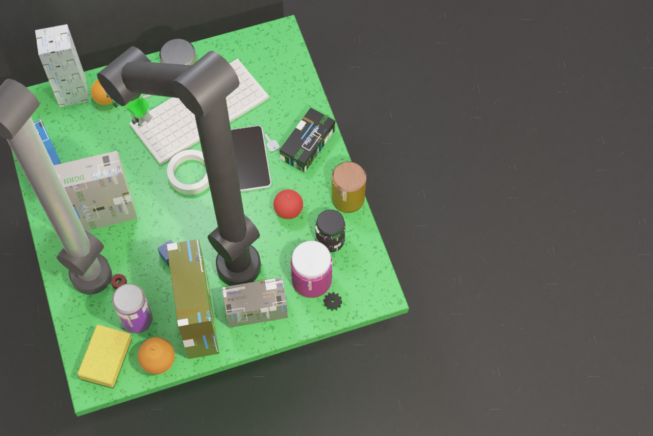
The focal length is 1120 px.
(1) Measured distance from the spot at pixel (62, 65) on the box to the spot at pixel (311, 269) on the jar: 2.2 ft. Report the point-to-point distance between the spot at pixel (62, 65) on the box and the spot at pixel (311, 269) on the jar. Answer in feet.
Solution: It comes to 2.2 ft.
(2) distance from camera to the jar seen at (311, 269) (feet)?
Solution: 7 ft.
